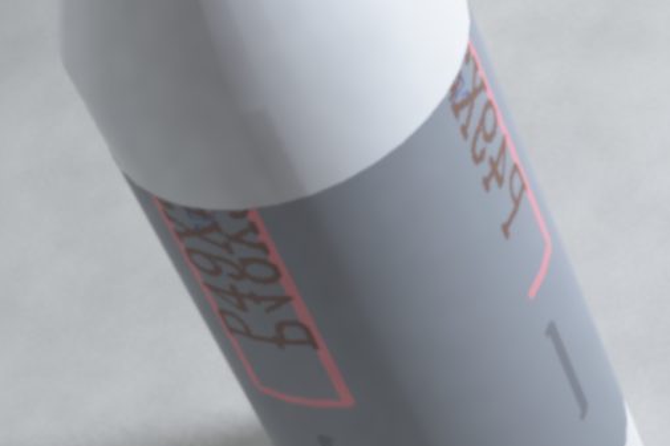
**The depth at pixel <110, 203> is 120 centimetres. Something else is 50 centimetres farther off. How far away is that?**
170 centimetres

